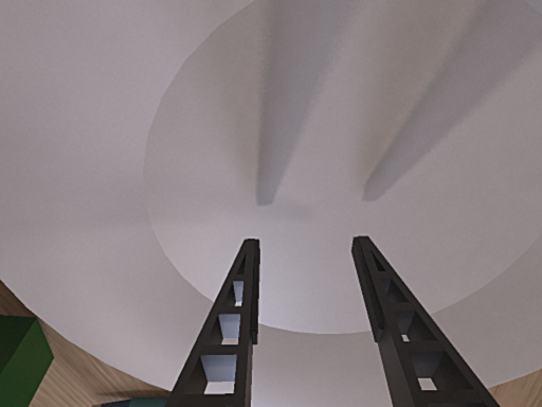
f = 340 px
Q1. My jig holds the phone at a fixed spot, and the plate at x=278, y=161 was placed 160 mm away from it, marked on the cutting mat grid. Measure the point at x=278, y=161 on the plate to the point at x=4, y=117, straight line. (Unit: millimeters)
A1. 111

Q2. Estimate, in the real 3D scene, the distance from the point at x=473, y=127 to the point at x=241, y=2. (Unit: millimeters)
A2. 111

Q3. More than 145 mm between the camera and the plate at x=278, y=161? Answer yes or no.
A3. Yes

